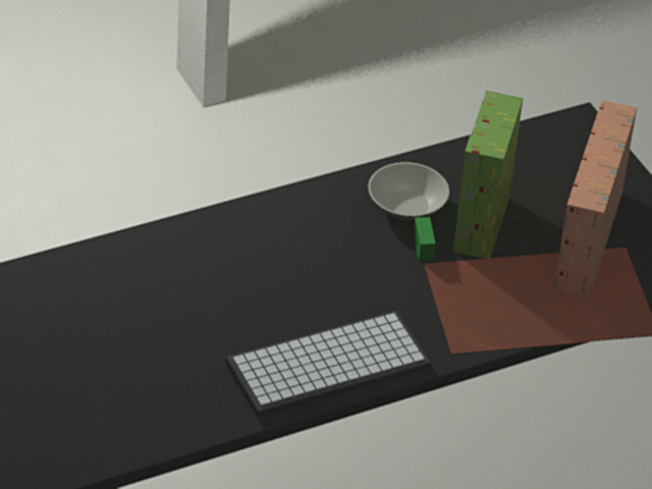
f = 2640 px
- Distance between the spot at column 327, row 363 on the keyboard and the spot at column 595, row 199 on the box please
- 0.51 metres
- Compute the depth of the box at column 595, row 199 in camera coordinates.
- 4.24 metres
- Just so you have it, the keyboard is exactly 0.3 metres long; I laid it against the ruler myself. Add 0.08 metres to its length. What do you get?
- 0.38 metres
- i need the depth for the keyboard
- 4.18 metres
